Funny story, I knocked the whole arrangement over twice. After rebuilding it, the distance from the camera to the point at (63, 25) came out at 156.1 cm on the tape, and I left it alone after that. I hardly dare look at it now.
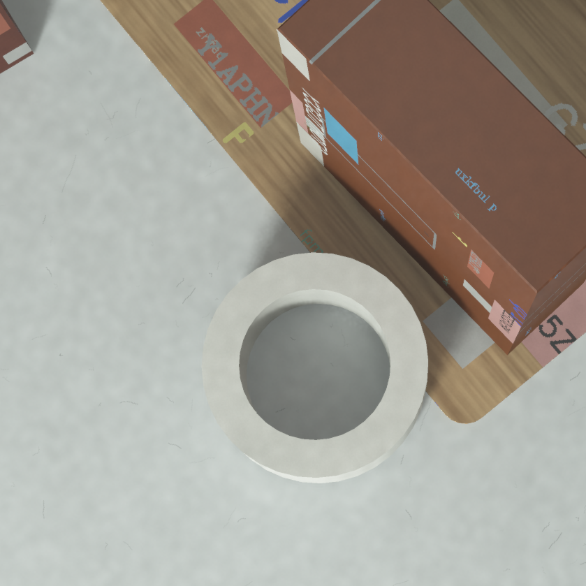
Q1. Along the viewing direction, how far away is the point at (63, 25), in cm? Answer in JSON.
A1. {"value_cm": 156.1}

